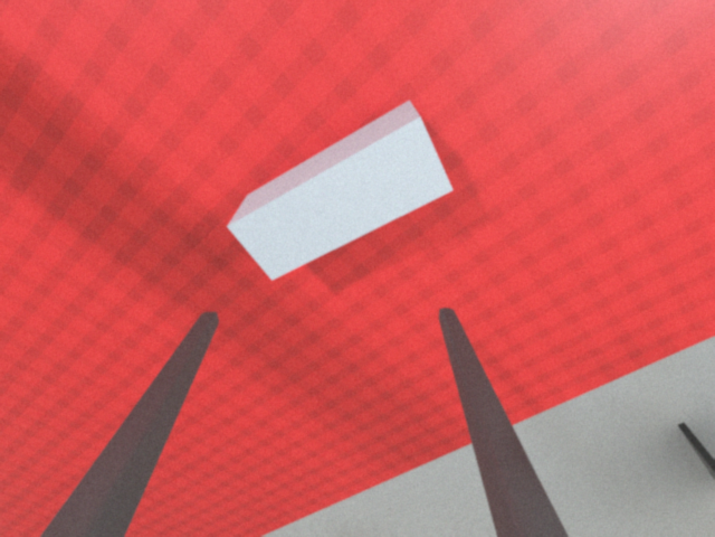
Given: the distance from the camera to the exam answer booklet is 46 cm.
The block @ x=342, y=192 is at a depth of 21.9 cm.
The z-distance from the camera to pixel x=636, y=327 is 34.2 cm.
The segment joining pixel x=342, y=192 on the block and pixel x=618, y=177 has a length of 20 cm.
